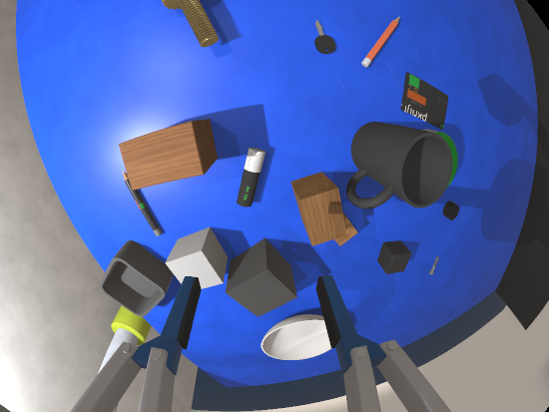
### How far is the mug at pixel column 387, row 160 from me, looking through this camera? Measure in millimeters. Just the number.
165

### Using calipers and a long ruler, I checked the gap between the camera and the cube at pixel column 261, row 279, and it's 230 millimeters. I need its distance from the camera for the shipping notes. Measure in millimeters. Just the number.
230

